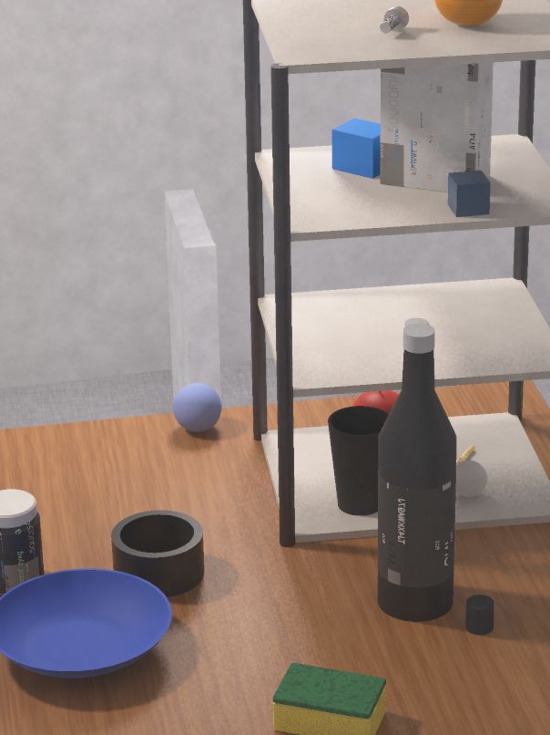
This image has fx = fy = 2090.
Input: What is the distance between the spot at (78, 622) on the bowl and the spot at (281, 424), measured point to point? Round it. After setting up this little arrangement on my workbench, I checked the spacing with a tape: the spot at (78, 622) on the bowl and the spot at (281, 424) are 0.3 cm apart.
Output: About 0.3m, going by the photo. Is 0.3 cm a typo?
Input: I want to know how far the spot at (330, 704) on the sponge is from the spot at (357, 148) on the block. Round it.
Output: Approximately 0.6m.
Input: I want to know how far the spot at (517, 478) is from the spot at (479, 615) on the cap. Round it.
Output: Approximately 0.3m.
